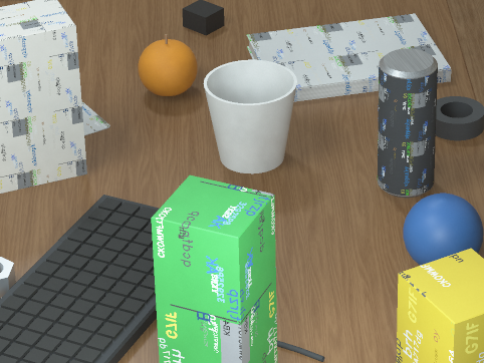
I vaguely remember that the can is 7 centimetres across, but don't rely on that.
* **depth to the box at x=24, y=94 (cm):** 179
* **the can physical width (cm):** 5
